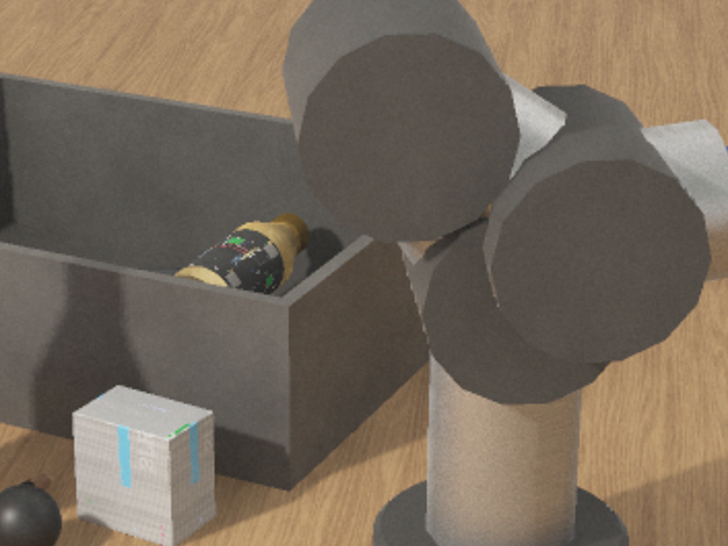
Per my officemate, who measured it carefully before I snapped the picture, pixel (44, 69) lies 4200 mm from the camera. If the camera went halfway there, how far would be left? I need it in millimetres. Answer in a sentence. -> That comes to 2100 mm.
